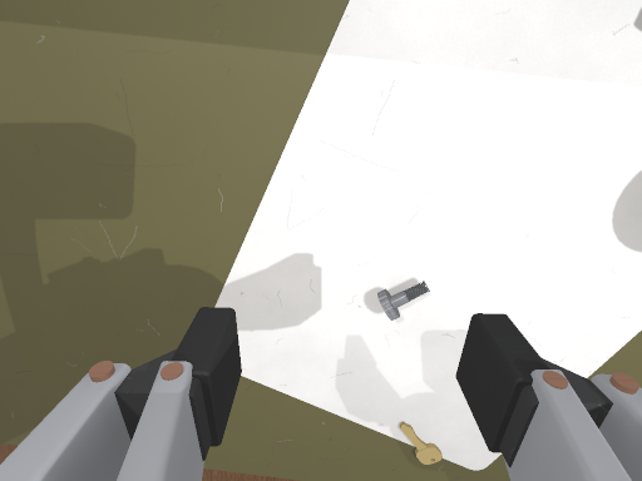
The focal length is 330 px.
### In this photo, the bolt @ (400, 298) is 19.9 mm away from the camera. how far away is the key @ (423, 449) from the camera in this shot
approx. 26.3 centimeters

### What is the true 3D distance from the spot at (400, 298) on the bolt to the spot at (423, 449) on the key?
approx. 15 centimeters

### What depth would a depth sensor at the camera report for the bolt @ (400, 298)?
19.9 mm can't be right. It looks like about 19.9 centimeters.

